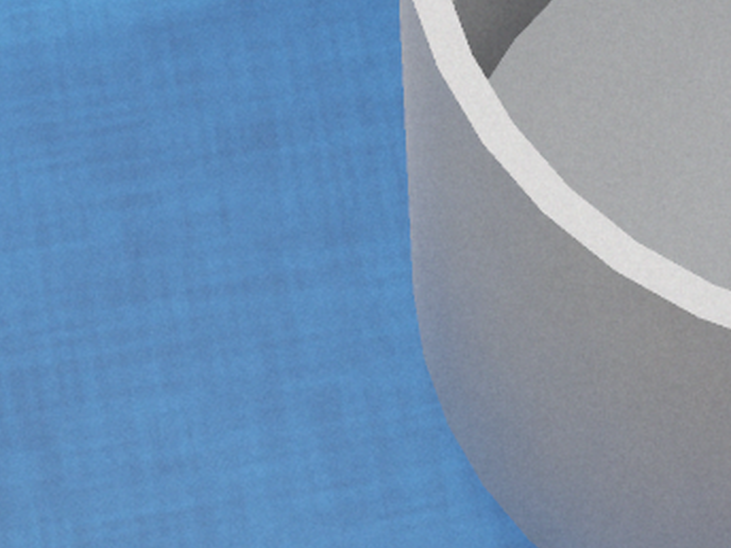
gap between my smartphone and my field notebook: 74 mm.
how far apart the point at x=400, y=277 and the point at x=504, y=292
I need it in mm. Looks like 72 mm.
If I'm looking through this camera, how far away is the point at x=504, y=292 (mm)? Its depth is about 344 mm.
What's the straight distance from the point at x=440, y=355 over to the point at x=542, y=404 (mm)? 34 mm or so.
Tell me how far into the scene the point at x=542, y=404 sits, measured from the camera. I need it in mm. The depth is 360 mm.
